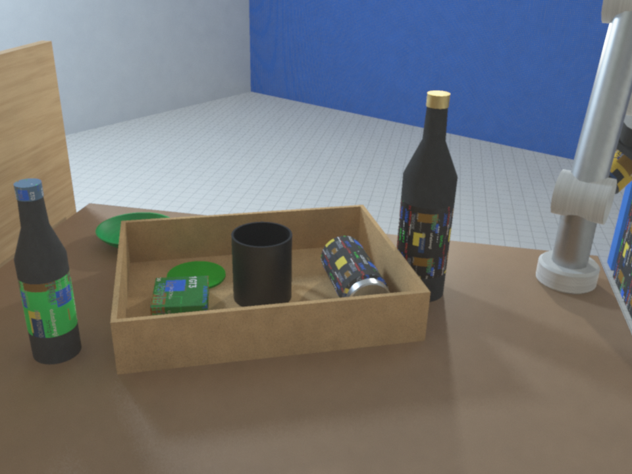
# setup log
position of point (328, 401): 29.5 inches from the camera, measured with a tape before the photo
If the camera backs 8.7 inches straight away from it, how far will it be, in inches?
38.2
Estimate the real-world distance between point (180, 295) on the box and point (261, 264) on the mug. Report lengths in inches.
4.9
